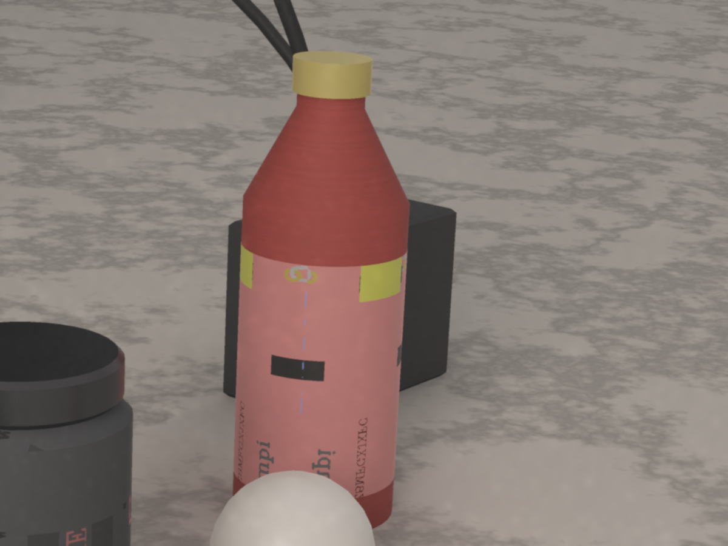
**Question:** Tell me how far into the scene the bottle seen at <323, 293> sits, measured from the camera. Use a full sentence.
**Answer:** The bottle seen at <323, 293> is at a depth of 29.1 in.

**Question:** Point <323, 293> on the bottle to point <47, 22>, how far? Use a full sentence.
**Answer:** The Euclidean distance from point <323, 293> on the bottle to point <47, 22> measures 52 in.

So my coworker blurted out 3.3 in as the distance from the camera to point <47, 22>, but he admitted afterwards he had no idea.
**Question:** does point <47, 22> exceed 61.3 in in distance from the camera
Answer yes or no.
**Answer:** yes

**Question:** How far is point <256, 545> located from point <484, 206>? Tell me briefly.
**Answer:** The Euclidean distance from point <256, 545> to point <484, 206> measures 27 in.

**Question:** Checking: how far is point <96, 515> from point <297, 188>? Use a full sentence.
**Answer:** The direct distance between point <96, 515> and point <297, 188> works out to 7.1 in.

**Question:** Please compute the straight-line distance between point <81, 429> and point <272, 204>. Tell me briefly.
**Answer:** The straight-line distance between point <81, 429> and point <272, 204> is 6.7 in.

